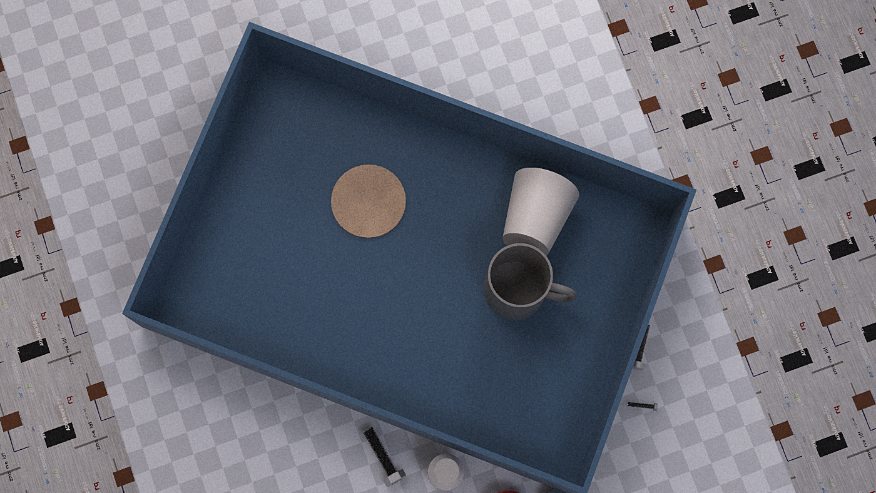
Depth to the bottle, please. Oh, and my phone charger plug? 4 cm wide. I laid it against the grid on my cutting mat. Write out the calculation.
Actual span ≈ 4.7 cm
Opposite edges: (432, 459), (458, 485)
Span in pixels = √((458 − 432)² + (485 − 459)²) = 37 px
Focal length ≈ 1390 px
Depth = focal length × actual span / span in pixels = 1390 × 4.7 / 37 = 176.6 cm
